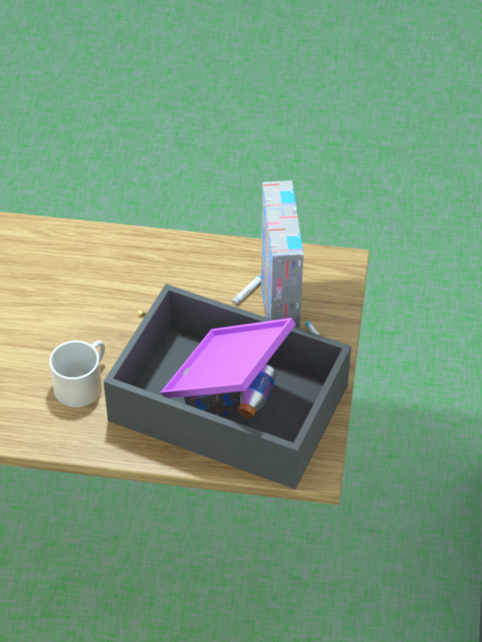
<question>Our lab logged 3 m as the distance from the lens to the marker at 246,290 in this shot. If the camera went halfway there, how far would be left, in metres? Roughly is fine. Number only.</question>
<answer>1.5</answer>
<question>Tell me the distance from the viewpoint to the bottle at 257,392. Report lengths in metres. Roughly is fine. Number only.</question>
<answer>2.7</answer>
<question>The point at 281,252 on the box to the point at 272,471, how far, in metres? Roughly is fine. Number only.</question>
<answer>0.4</answer>
